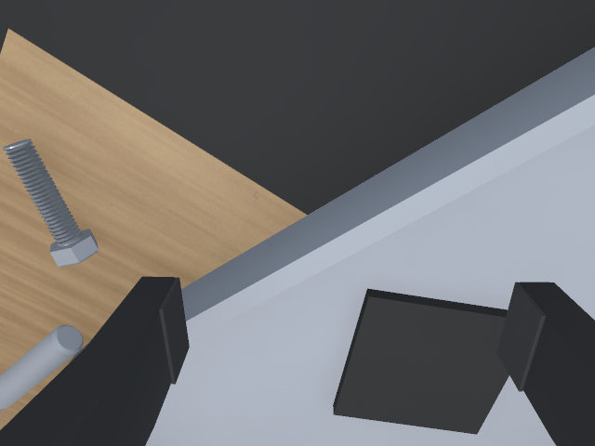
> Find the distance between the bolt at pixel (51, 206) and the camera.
12.6cm
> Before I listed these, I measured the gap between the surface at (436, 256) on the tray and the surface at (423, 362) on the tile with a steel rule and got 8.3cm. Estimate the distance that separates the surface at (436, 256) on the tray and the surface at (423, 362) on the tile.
8.3cm
